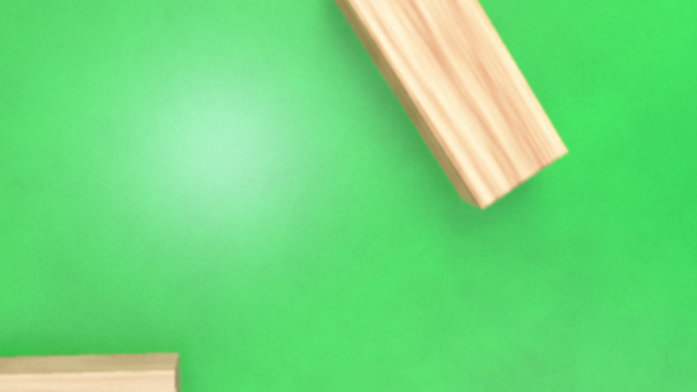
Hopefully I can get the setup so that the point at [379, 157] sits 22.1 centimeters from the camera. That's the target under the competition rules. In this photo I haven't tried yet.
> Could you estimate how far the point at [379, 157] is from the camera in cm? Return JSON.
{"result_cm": 19}
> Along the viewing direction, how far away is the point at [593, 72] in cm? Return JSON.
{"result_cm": 19.7}
